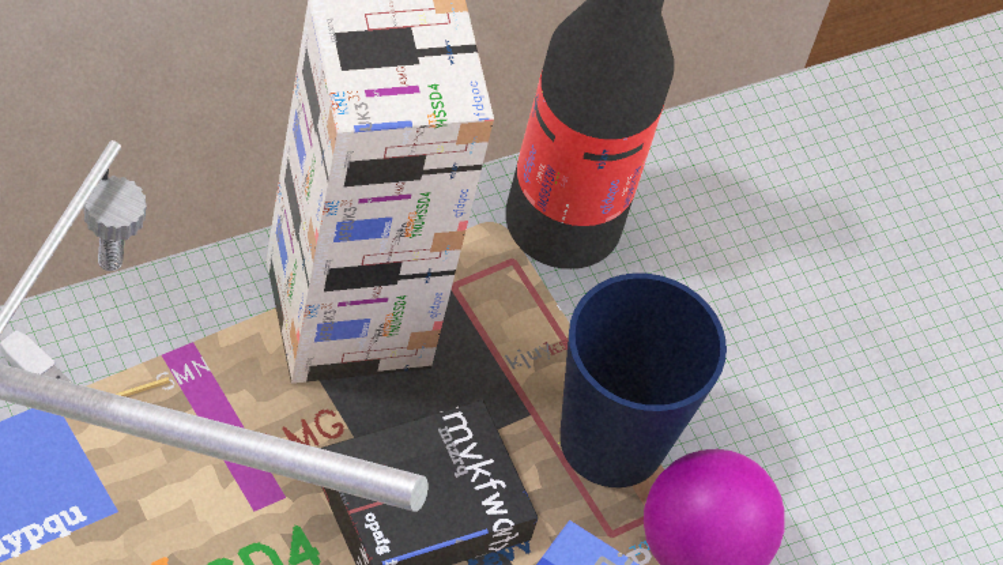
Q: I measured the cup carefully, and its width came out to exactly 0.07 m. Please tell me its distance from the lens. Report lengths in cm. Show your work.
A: Real span ≈ 7.0 cm (from the question)
Opposite edges: (565, 374), (712, 387)
Span in pixels = √((712 - 565)² + (387 - 374)²) = 148 px
Focal length ≈ 3460 px
Depth = focal length × real span / span in pixels = 3460 × 7.0 / 148 = 163.6 cm
